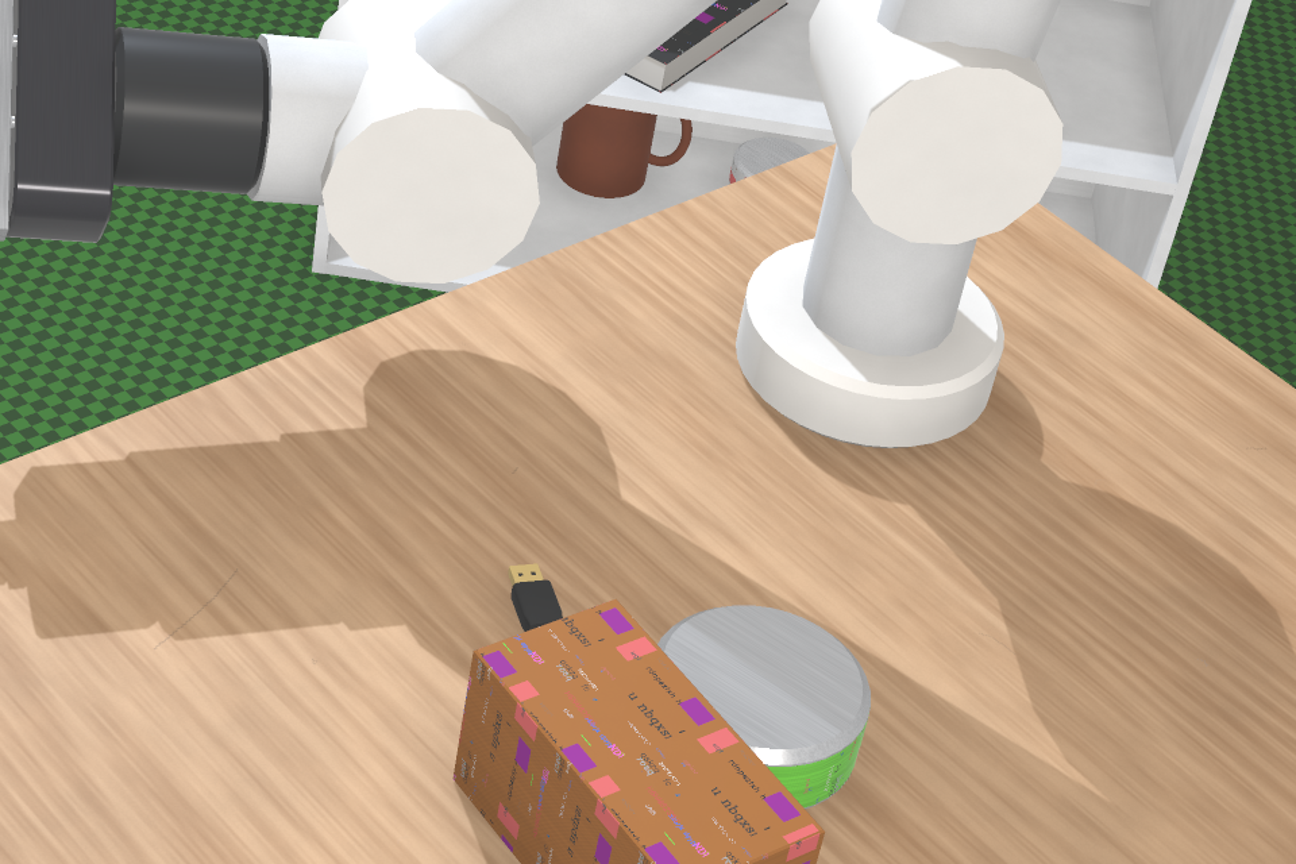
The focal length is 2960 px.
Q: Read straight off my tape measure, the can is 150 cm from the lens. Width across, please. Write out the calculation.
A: Depth ≈ 150.0 cm (from the question)
Edge pixels: (717, 608), (855, 760)
Span in pixels = √((855 − 717)² + (760 − 608)²) = 205 px
True span = depth × span in pixels / focal length = 150.0 × 205 / 2960 = 10.4 cm
